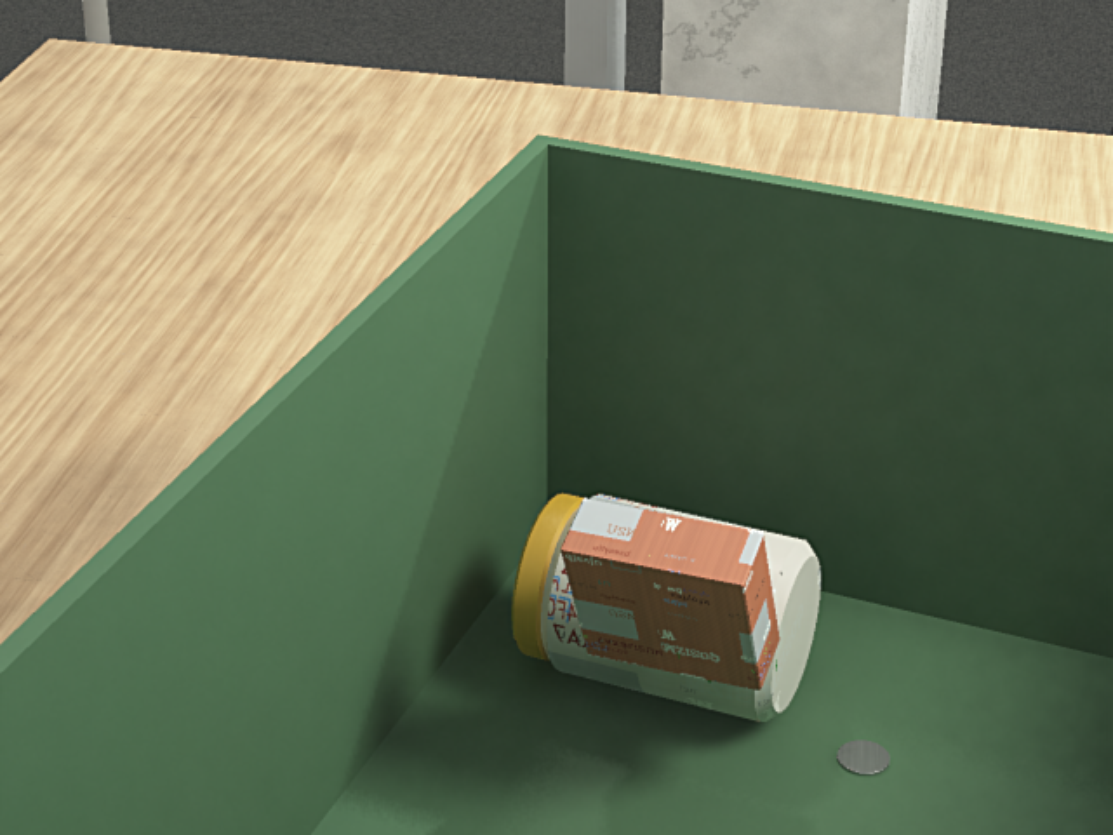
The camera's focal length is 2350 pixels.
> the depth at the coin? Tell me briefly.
It's roughly 106.1 centimetres from the lens.
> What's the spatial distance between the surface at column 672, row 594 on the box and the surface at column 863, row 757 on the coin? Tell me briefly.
Close to 14.4 centimetres.
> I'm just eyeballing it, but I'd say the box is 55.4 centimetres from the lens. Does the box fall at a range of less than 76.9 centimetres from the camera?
Nope
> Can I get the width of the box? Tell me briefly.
Close to 9 centimetres.
